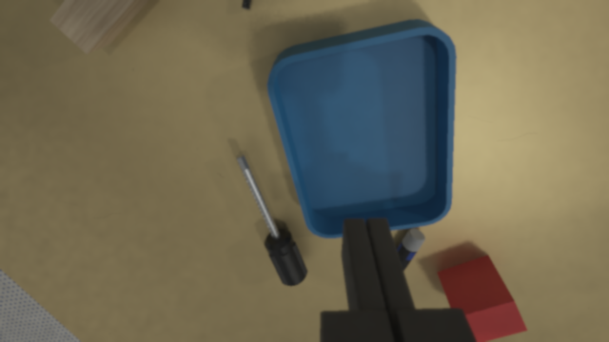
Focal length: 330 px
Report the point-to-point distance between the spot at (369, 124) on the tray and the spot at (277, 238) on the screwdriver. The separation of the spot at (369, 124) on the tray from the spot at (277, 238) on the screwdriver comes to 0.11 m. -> The segment joining the spot at (369, 124) on the tray and the spot at (277, 238) on the screwdriver has a length of 0.11 m.
